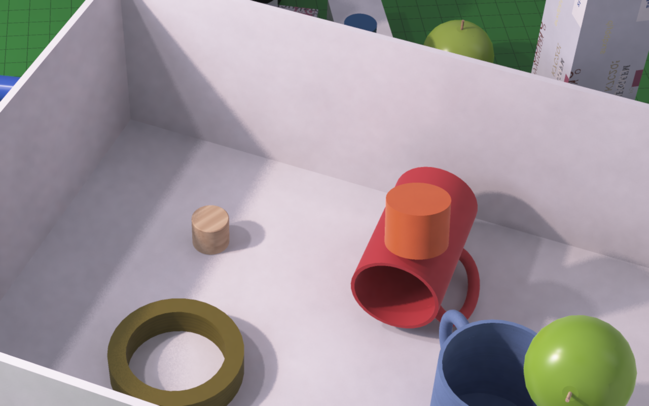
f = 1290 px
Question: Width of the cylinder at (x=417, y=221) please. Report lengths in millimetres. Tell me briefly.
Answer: Just about 47 mm.

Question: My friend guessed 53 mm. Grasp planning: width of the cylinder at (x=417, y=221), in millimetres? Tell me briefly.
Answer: I'd put it at 47 mm.

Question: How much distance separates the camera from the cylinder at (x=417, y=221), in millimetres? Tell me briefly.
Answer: It's 949 mm away.

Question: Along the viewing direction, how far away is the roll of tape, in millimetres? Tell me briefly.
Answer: It's 1021 mm away.

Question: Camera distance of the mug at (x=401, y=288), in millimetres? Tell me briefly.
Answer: About 1053 mm.

